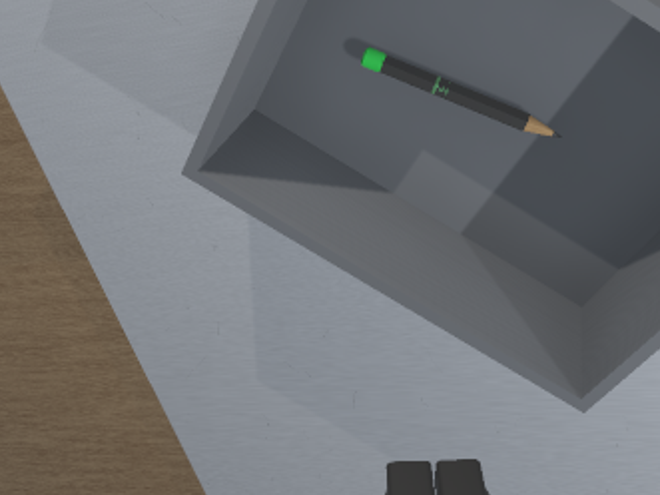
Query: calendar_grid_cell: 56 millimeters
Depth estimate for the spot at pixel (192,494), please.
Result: About 2207 millimeters from the camera.
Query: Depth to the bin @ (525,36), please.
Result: It's 320 millimeters away.
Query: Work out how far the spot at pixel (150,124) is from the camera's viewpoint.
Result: Around 409 millimeters.
